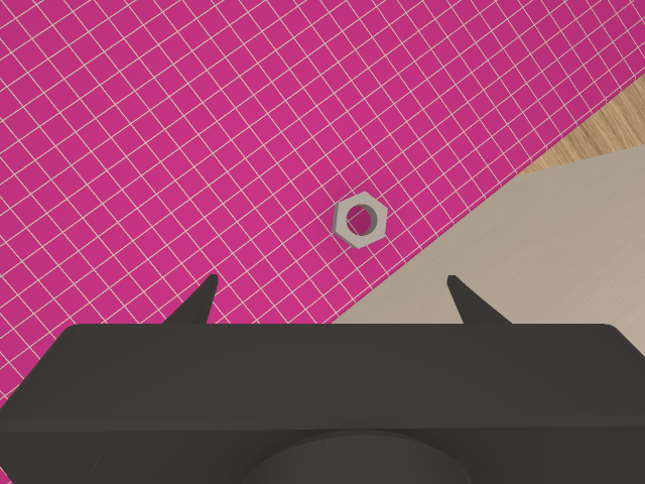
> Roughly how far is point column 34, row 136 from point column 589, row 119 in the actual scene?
1.52 m.
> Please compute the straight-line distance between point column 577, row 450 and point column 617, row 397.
0.014 m.
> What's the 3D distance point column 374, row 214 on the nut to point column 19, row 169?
0.222 m.
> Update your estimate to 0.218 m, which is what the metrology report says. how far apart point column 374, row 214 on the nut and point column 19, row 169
0.218 m.
